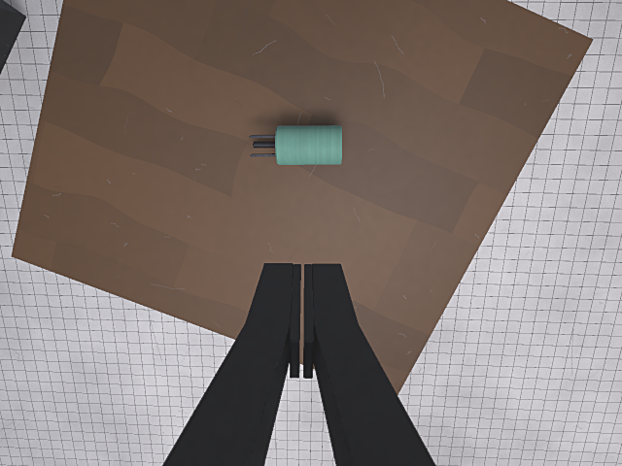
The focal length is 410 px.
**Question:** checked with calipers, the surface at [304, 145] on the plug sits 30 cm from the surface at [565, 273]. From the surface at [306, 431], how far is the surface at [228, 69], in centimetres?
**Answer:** 40.9

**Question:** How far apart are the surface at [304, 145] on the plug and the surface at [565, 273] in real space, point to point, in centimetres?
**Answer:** 30

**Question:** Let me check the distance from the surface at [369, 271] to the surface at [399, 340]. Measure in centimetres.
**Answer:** 8.8

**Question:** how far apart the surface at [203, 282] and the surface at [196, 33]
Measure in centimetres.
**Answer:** 24.3

